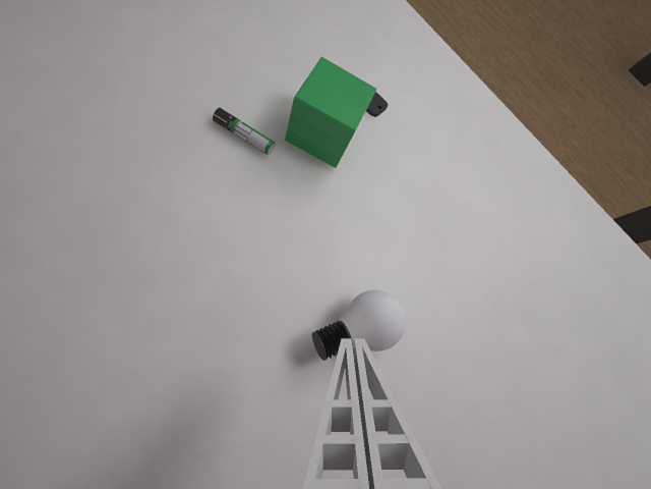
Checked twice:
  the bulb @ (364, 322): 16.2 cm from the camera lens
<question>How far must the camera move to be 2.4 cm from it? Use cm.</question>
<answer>That comes to 13.8 cm.</answer>
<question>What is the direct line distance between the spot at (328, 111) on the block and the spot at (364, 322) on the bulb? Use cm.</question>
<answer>It comes to 12.8 cm.</answer>
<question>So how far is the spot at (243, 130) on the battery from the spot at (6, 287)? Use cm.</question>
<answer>15.3 cm</answer>
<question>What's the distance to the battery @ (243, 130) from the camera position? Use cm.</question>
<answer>The depth is 20.4 cm.</answer>
